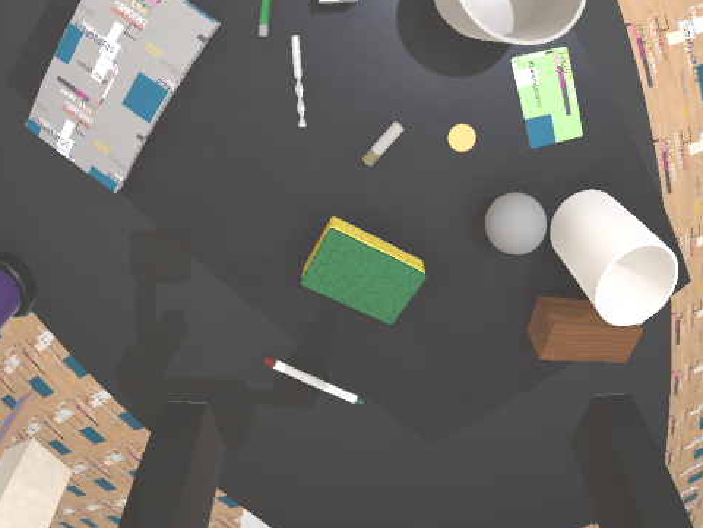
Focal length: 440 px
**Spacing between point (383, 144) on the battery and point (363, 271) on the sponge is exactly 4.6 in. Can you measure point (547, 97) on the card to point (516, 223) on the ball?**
approx. 4.7 in

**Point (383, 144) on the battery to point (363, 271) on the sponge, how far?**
4.6 in

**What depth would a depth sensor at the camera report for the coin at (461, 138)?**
approx. 14.6 in

